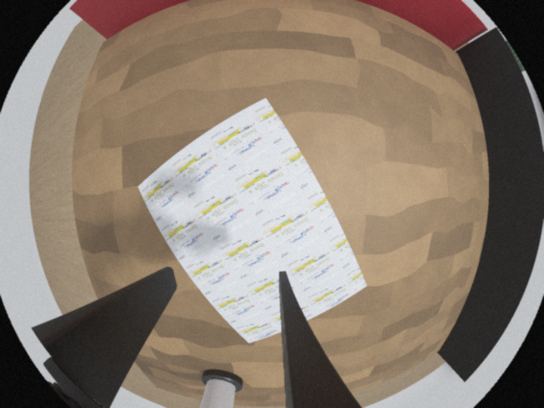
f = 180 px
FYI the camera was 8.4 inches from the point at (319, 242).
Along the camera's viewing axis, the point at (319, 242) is 8.4 inches out.
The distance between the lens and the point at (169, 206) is 8.1 inches.
